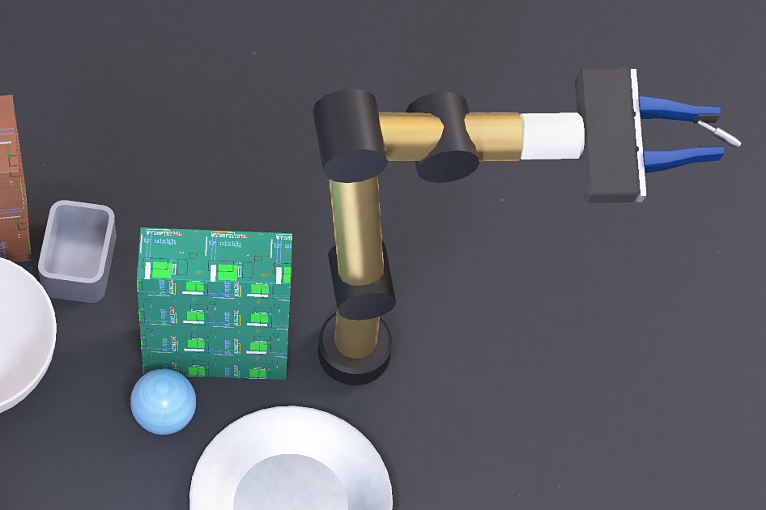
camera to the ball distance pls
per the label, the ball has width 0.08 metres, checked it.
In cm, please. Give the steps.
Physical span ≈ 8.0 cm (given)
Opposite edges: (130, 401), (195, 401)
Span in pixels = 195 − 130 = 65 px
Focal length ≈ 2460 px
Distance = focal length × physical span ÷ span in pixels = 2460 × 8.0 ÷ 65 = 302.8 cm
